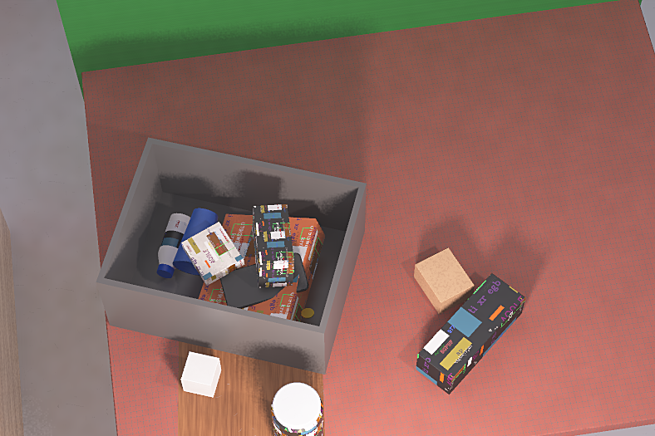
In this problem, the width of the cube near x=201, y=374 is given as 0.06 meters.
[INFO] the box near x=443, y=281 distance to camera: 2.56 meters.
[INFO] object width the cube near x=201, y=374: 0.06 meters.
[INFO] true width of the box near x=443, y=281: 0.08 meters.
